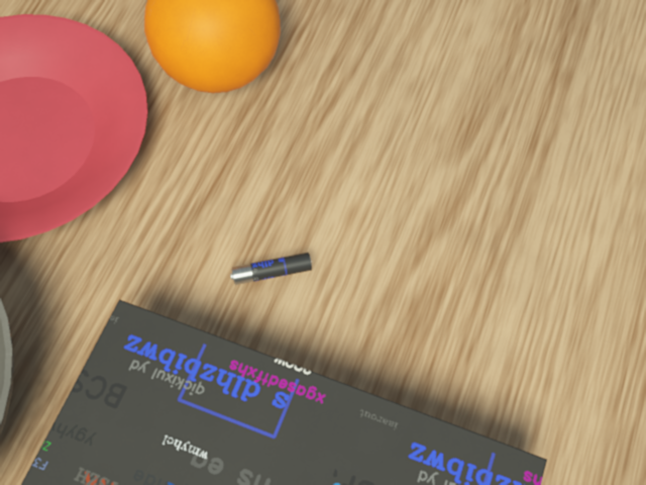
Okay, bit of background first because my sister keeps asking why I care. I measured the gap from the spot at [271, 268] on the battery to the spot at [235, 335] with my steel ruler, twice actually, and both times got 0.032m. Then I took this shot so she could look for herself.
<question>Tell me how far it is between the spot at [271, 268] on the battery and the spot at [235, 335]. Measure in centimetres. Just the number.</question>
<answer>3.2</answer>
